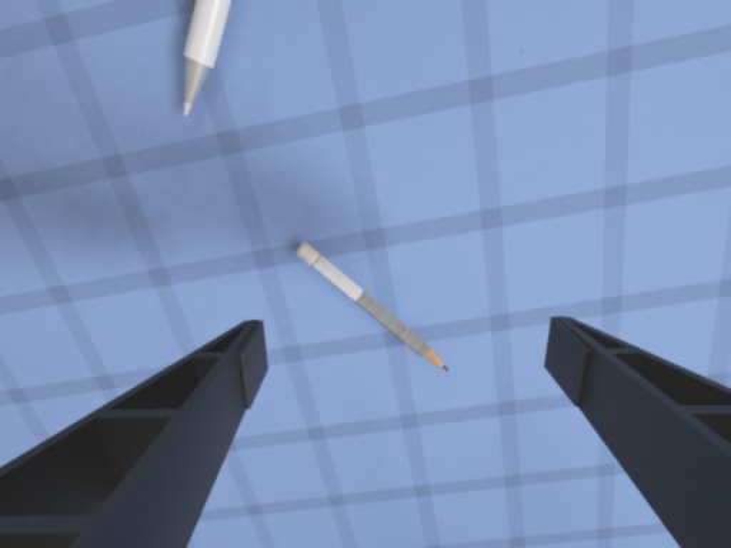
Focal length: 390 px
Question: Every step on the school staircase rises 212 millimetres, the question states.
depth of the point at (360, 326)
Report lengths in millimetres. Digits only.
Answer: 200

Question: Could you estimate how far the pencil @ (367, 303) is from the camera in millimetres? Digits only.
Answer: 187

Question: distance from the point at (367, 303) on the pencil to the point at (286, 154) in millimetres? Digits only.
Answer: 77

